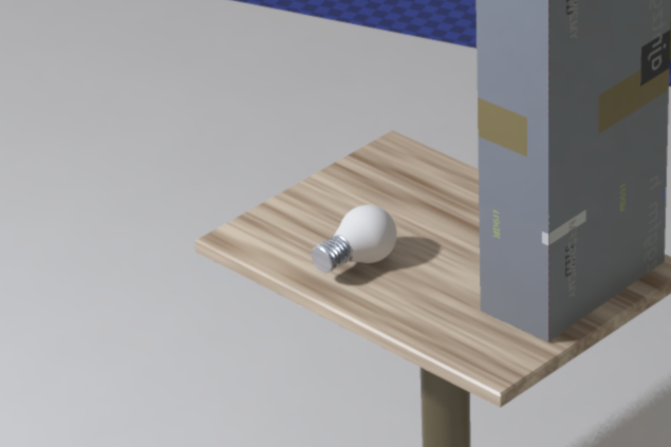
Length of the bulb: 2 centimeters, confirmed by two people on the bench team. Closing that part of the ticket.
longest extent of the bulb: 2 centimeters
